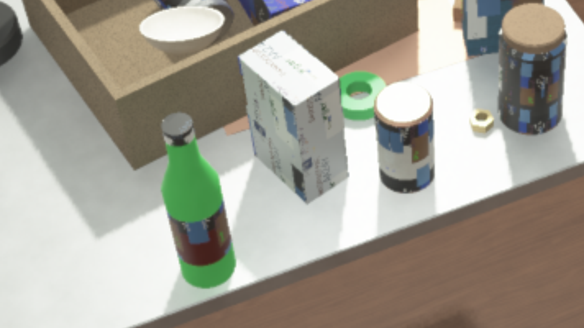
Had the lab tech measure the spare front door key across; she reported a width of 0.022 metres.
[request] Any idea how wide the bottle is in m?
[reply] ~0.06 metres
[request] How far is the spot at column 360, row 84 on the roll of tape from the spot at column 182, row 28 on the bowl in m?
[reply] ~0.23 metres
